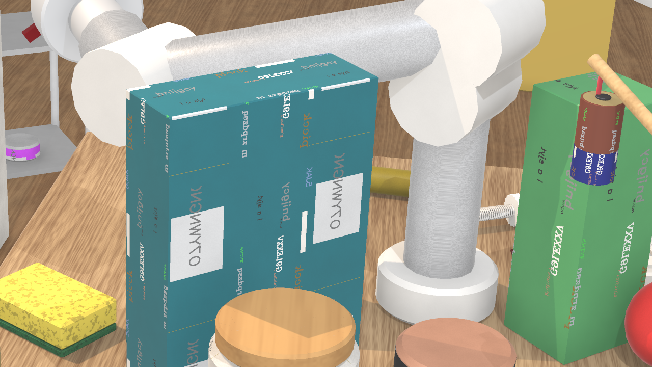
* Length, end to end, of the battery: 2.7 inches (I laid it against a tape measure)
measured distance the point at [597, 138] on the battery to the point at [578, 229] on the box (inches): 9.6
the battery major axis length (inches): 2.7
